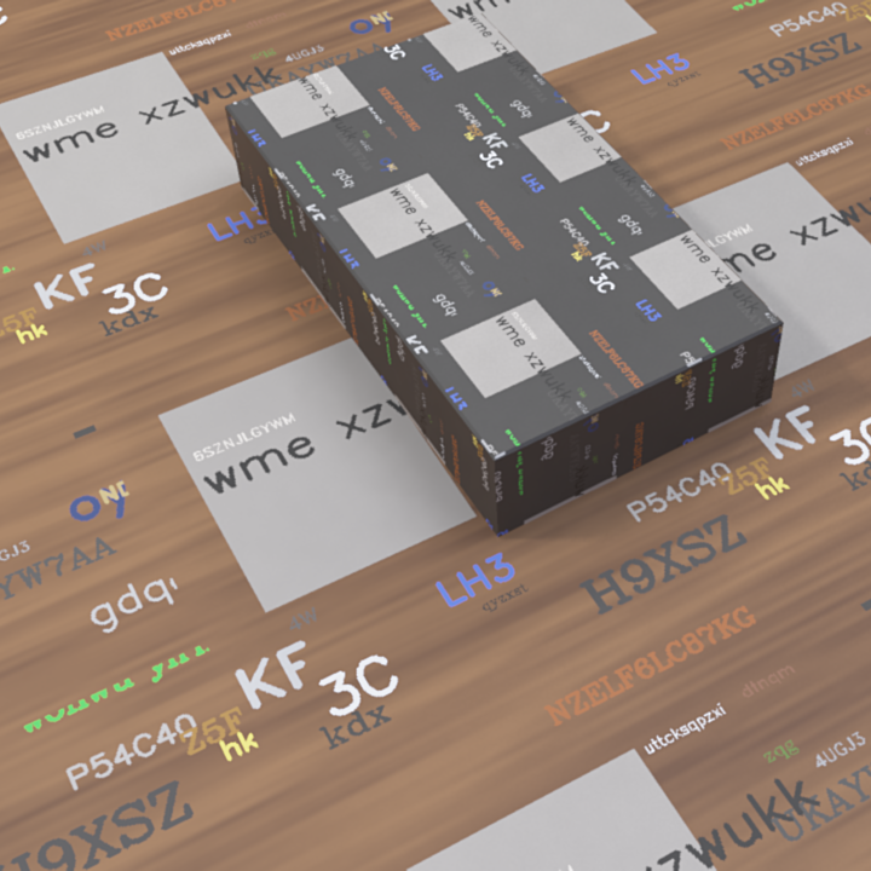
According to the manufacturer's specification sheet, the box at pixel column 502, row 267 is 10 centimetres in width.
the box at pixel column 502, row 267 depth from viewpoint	45.5 centimetres
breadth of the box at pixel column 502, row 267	10 centimetres
